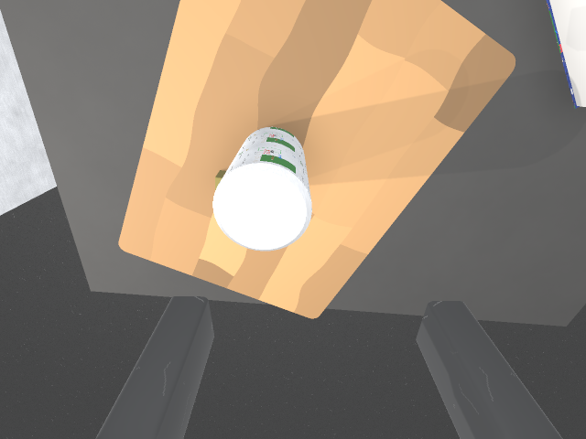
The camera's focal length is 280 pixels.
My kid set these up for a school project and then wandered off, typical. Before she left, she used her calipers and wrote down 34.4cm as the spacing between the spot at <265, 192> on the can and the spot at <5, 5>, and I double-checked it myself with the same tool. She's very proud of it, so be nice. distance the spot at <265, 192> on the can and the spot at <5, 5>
34.4cm

